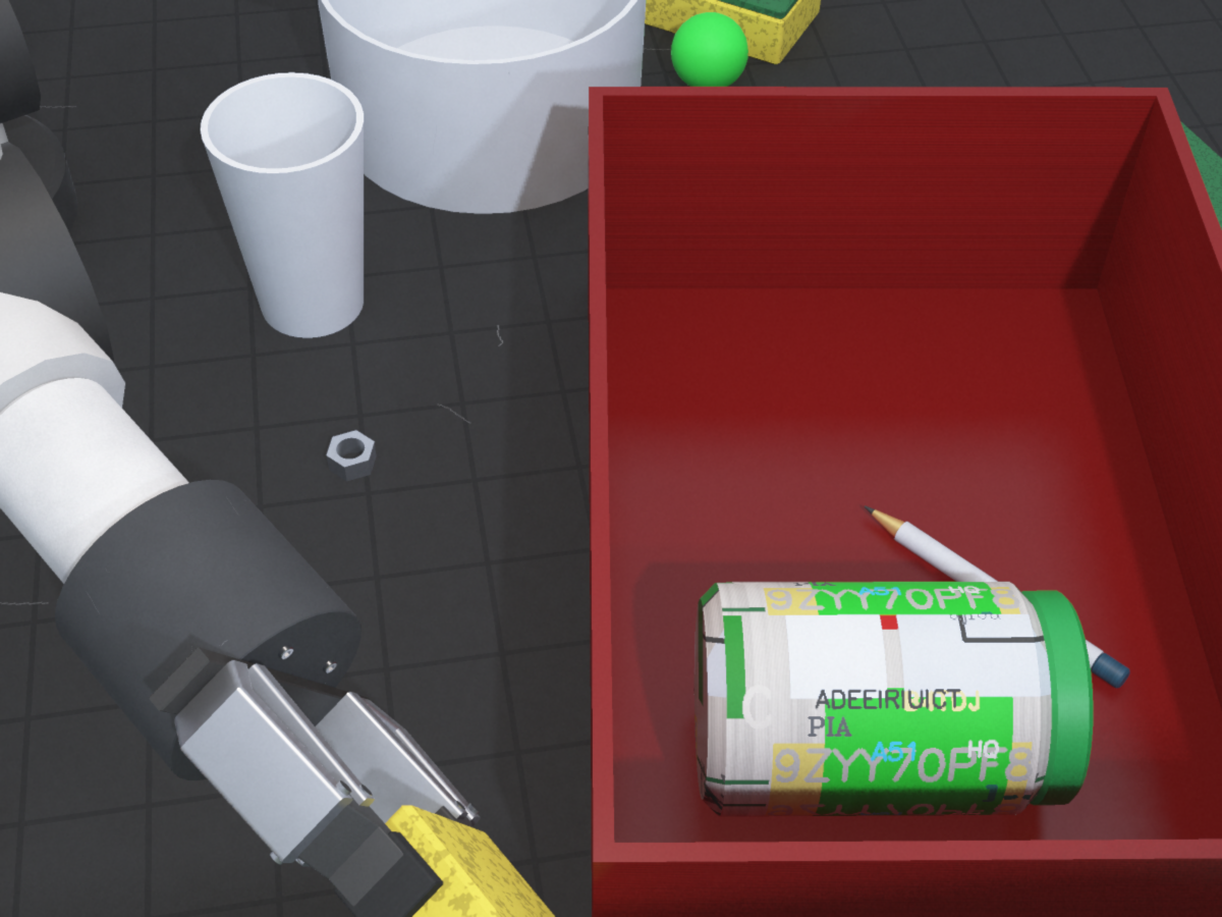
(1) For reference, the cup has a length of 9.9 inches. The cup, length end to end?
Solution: 9.9 inches
